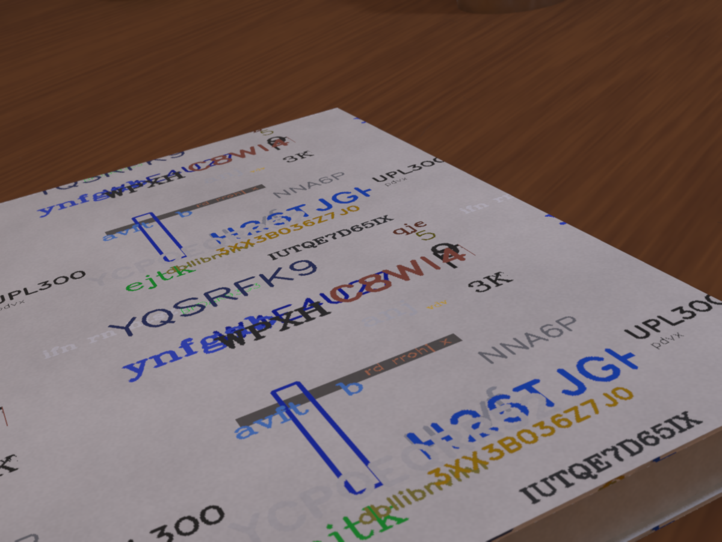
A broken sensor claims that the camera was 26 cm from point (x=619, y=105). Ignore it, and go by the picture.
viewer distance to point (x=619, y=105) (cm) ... 35.8
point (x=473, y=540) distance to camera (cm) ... 14.5
